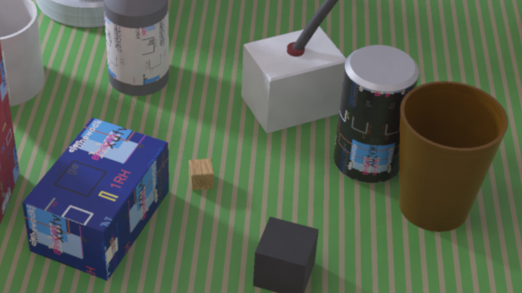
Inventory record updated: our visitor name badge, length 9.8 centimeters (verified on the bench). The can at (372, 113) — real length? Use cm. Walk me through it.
Depth: about 95.8 cm
Edges: (361, 182), (386, 46)
Apparent span = sqrt((386 - 361)^2 + (182 - 46)^2) = 138 px
Focal length: about 1030 px
True span = depth * apparent span / focal length = 95.8 * 138 / 1030 = 12.8 cm
